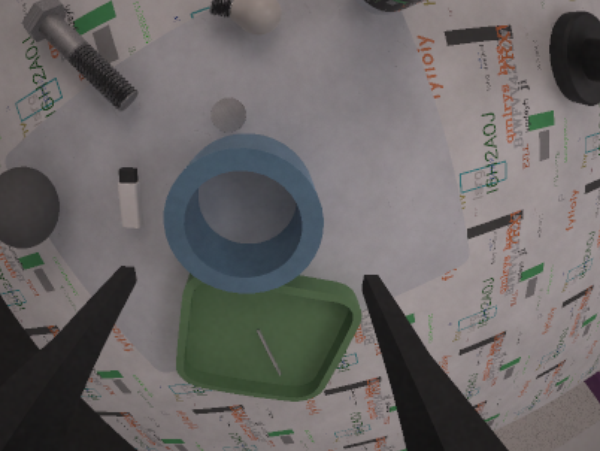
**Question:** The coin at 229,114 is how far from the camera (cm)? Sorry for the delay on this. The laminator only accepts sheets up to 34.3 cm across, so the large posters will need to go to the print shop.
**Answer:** 22 cm or so.

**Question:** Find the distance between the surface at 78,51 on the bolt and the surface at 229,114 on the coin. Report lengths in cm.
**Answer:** About 11.9 cm.

